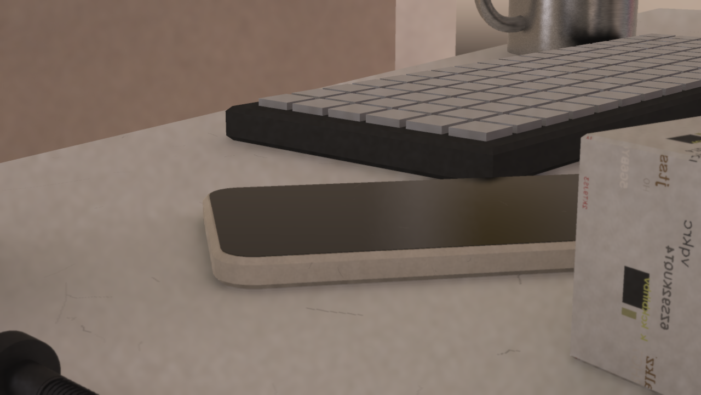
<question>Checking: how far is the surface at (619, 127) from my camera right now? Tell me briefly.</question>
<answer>0.435 meters from the camera.</answer>
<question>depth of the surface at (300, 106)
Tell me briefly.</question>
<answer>The camera is 0.44 meters from the surface at (300, 106).</answer>
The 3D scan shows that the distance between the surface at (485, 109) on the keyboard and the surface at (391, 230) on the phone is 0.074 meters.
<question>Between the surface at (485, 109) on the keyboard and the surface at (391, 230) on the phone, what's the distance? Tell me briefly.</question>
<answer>Straight line: 0.074 meters.</answer>
